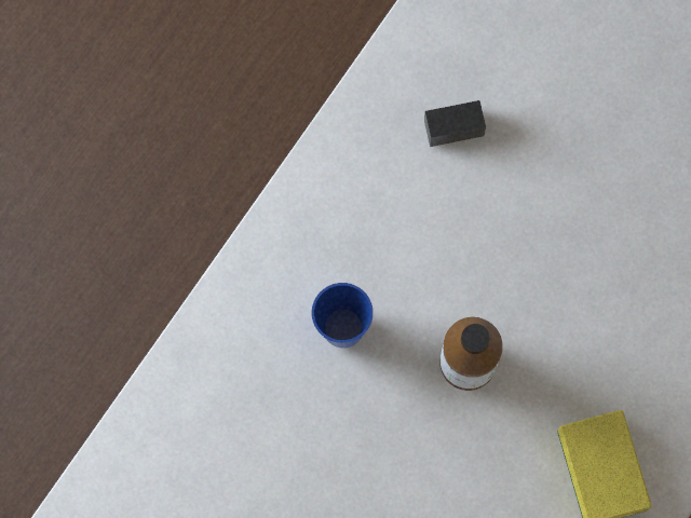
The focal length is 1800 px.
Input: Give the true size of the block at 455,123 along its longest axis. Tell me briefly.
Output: Estimated 0.2 ft.
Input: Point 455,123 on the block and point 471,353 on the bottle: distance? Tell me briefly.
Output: roughly 1 ft
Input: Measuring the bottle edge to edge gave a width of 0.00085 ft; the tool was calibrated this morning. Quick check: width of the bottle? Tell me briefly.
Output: It looks closer to 0.2 ft, so I'd double-check that 0.00085 ft.
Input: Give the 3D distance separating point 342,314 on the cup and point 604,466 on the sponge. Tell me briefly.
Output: 1.1 ft or so.
